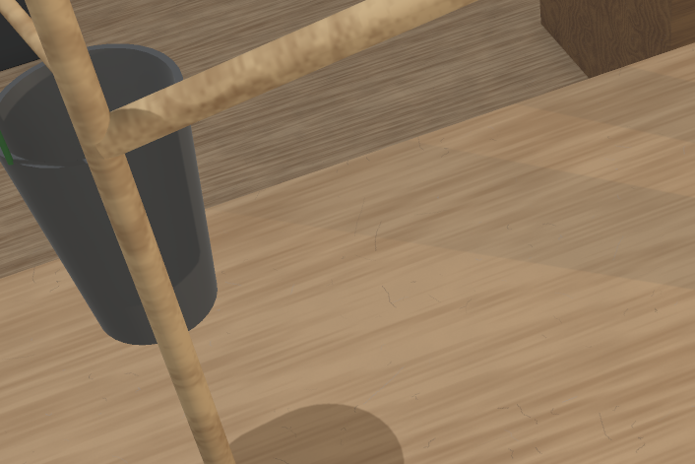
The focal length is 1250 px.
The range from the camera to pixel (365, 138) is 197.6 cm.
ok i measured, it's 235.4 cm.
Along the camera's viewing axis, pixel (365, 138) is 235.4 cm out.
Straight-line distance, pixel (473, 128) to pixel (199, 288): 37.8 cm.
